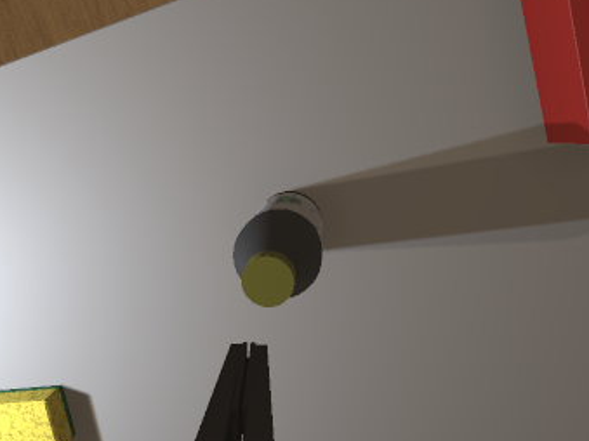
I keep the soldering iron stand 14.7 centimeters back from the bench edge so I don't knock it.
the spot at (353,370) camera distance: 45.2 centimeters
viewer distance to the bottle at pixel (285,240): 28 centimeters
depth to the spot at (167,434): 47.9 centimeters
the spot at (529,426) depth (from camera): 45.1 centimeters
